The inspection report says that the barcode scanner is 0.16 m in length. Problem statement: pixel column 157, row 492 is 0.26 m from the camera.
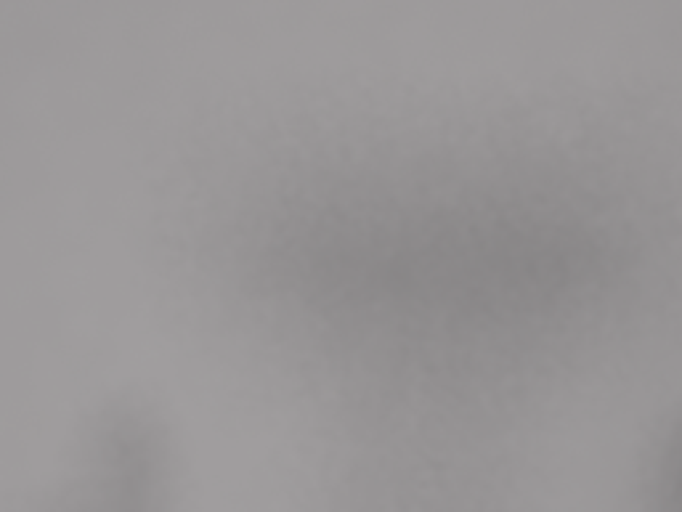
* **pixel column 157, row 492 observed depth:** 0.26 m
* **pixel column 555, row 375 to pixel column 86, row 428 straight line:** 0.11 m
